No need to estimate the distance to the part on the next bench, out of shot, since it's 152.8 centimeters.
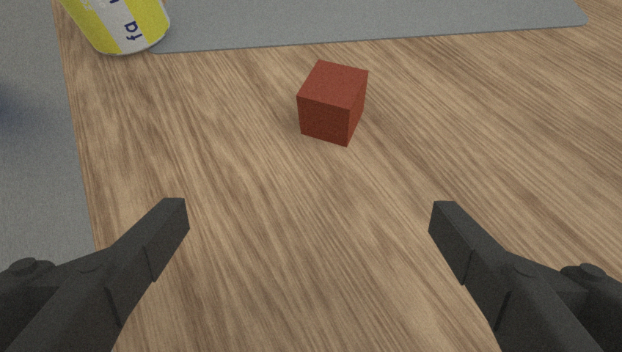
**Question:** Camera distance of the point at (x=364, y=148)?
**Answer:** Roughly 20.9 centimeters

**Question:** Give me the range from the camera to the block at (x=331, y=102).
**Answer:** Roughly 18.3 centimeters

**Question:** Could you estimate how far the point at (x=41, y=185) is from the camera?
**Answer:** Roughly 127.8 centimeters

